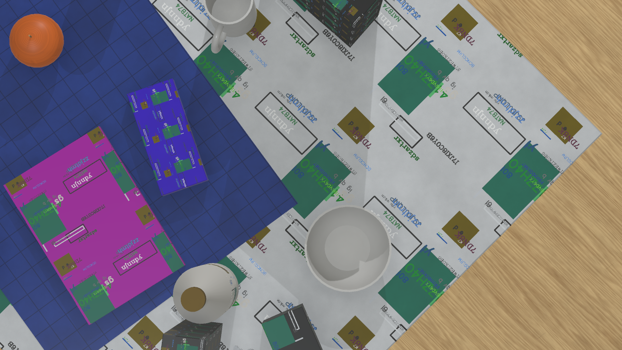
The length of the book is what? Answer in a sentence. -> I'd put the book at 0.24 meters.
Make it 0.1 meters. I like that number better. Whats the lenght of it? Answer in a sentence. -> I'd say 0.24 meters.
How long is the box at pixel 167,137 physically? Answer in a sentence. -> I'd say 0.16 meters.
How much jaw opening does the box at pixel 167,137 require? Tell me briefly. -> Something like 0.07 meters.
